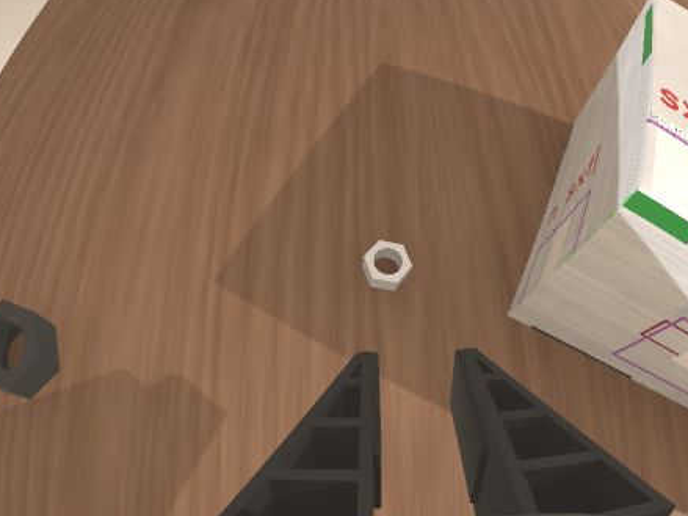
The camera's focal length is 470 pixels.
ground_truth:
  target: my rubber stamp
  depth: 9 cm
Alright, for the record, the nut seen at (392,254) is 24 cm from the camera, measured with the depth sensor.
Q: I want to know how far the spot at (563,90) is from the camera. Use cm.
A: Around 31.2 centimeters.
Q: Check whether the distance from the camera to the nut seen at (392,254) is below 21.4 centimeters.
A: No.
